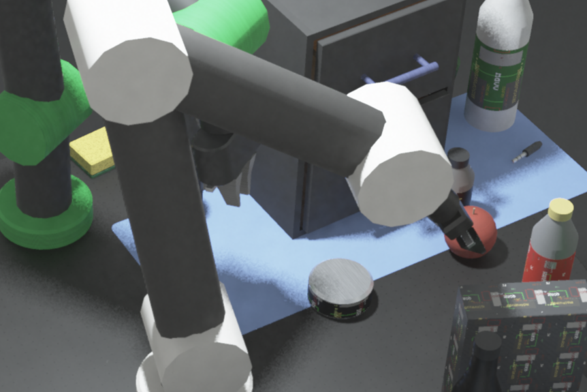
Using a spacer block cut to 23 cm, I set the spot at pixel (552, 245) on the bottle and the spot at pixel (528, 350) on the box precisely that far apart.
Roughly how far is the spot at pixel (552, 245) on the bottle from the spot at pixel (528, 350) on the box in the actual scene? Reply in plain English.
No need to estimate: it's 23 cm.
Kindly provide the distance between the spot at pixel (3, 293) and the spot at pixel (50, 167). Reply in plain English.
18 cm
